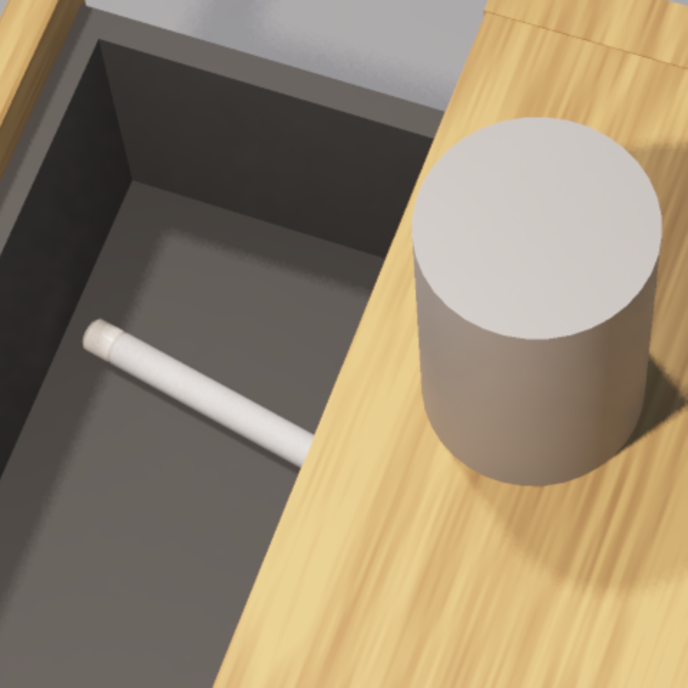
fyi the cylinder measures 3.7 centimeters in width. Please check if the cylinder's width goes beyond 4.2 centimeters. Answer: No.
